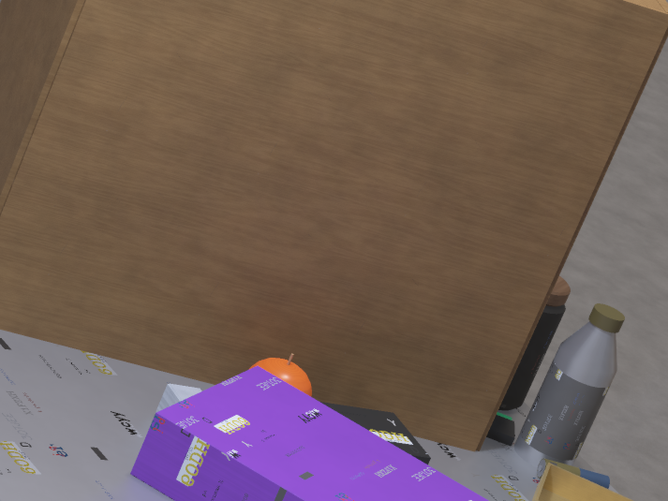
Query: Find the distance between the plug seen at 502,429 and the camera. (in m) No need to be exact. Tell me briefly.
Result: 3.5 meters or so.
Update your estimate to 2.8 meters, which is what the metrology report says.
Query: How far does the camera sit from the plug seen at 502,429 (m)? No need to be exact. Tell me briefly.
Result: That's given as 2.8 meters.
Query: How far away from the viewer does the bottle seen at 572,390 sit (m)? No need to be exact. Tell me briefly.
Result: Depth: 2.8 meters.
